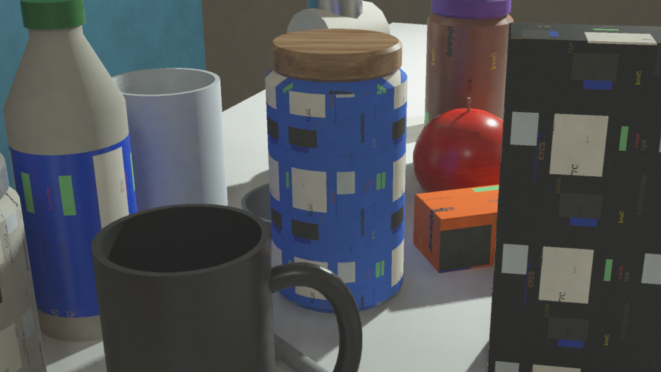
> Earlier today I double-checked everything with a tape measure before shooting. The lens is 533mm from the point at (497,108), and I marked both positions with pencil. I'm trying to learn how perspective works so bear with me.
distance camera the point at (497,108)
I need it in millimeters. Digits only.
533
